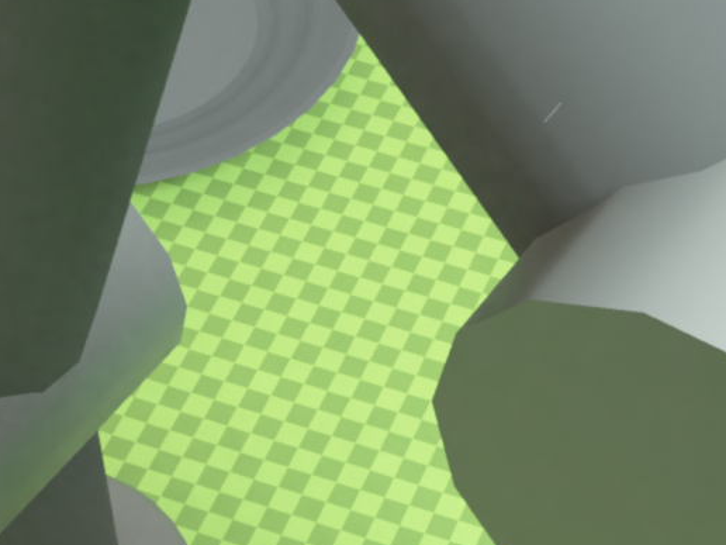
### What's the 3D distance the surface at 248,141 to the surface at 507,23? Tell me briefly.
I get 63.5cm.

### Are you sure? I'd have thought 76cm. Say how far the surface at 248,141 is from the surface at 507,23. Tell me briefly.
That's roughly 63.5cm.

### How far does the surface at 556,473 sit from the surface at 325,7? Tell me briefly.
70.5cm or so.

